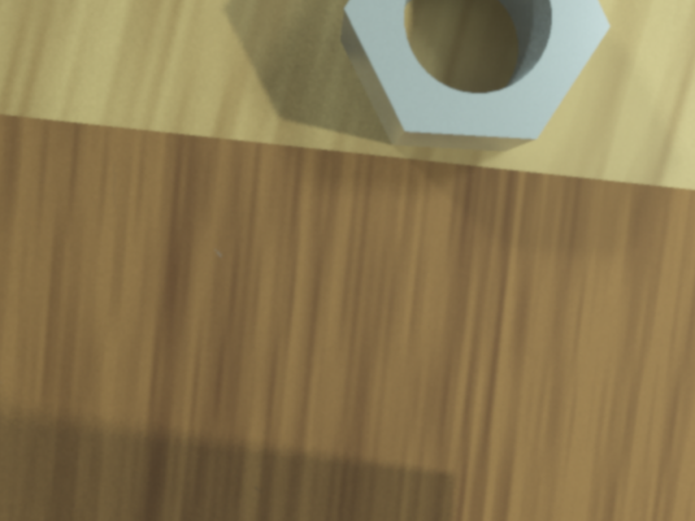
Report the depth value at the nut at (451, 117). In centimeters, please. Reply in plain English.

Relative to the camera, the nut at (451, 117) sits at a depth of 12.2 centimetres.

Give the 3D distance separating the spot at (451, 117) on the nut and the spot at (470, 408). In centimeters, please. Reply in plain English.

In the real scene, the spot at (451, 117) on the nut and the spot at (470, 408) are separated by 5.8 centimetres, point to point.

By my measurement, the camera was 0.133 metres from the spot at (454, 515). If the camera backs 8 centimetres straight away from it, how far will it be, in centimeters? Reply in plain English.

That comes to 21.3 centimetres.

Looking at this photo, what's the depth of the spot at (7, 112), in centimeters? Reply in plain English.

The camera sees the spot at (7, 112) at a depth of 12.7 centimetres.

